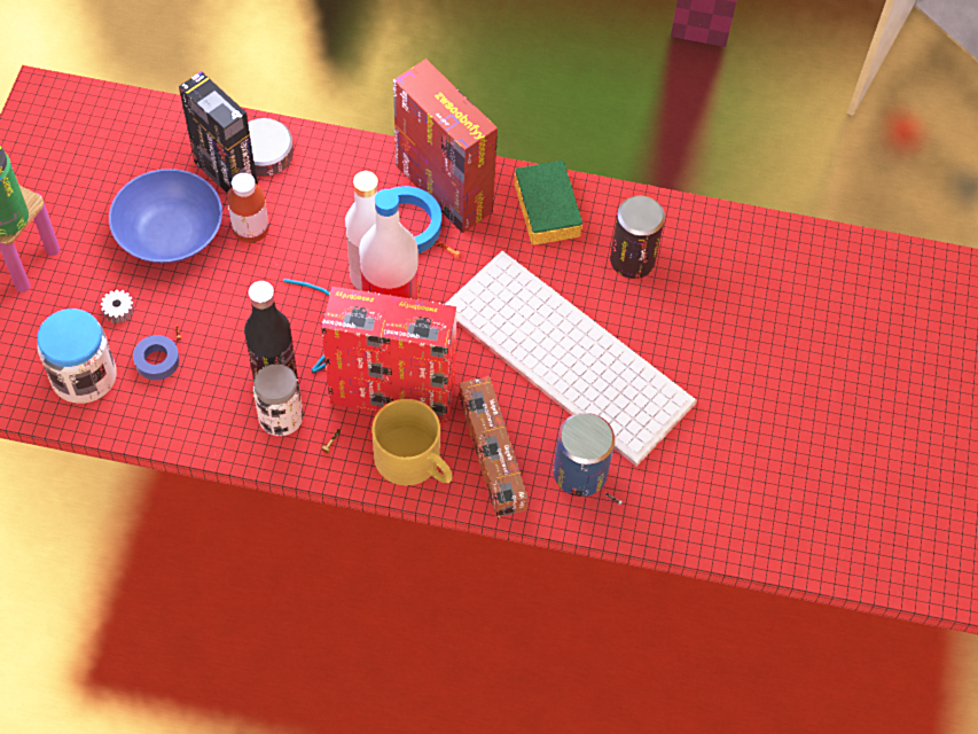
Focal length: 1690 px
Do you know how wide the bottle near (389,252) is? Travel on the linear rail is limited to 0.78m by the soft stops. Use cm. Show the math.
Depth ≈ 218.2 cm
Edges: (360, 244), (416, 244)
Apparent size = 416 − 360 = 56 px
Actual size = depth × apparent size ÷ focal length = 218.2 × 56 ÷ 1690 = 7.2 cm
